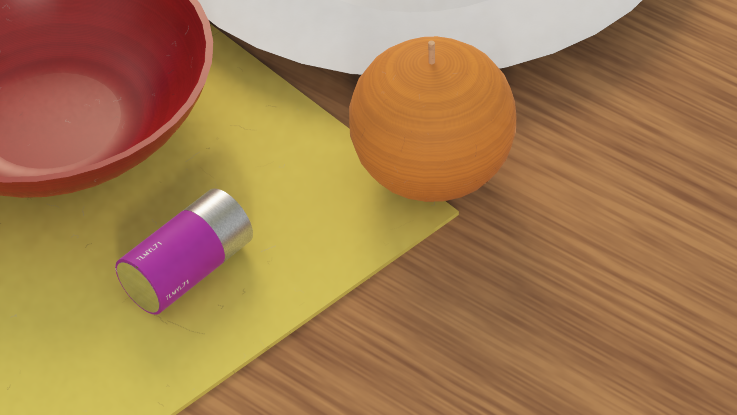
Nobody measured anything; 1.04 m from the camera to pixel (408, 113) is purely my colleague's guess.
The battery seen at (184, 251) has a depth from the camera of 0.77 m.
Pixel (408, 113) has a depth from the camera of 0.77 m.
